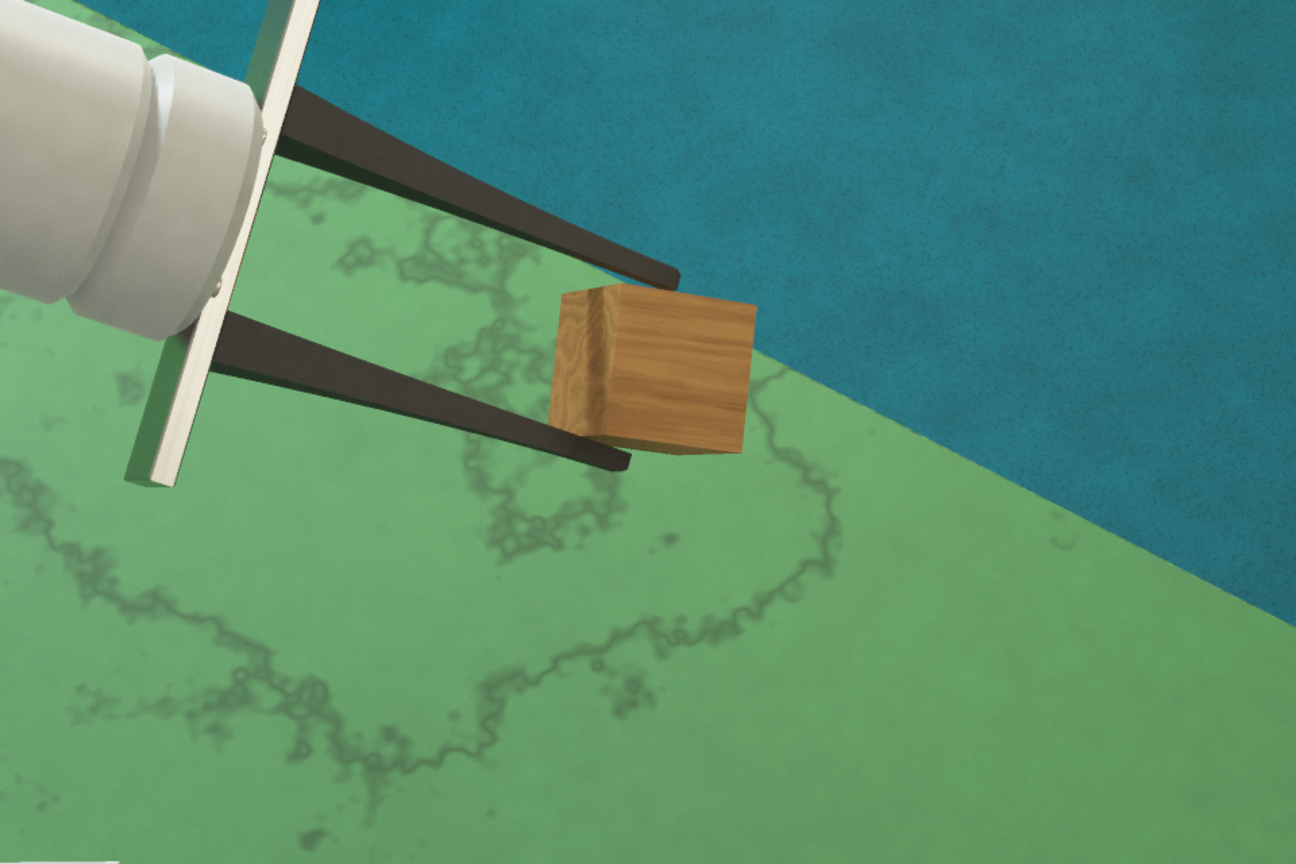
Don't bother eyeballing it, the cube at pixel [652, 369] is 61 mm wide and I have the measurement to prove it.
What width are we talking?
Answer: 61 mm
